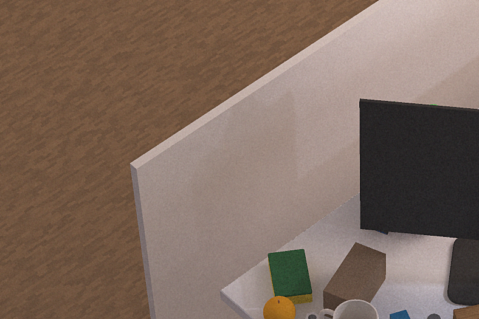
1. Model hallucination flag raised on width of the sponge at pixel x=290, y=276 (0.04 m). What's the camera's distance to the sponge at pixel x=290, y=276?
4.05 m
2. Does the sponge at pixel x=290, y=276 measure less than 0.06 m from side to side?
nope
